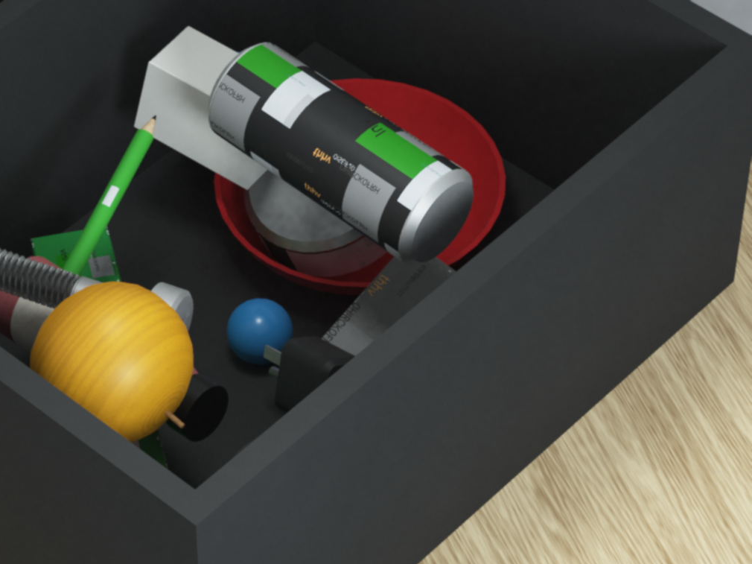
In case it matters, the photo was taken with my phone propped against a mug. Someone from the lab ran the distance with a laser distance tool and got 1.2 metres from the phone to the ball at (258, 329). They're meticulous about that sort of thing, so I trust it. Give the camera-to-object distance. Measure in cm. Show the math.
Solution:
Depth ≈ 120.0 cm, as given
There's nothing to calculate: the depth is 120.0 cm.
